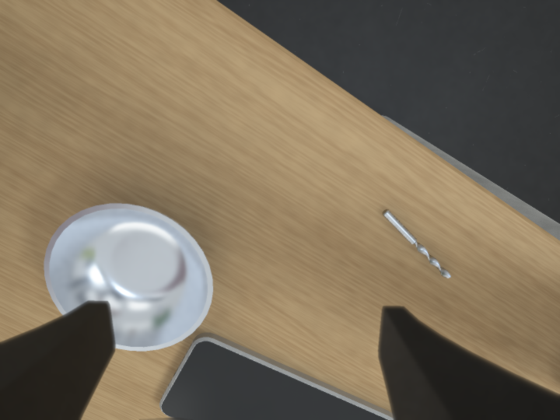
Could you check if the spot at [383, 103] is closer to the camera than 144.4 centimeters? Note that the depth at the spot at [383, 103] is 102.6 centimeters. yes
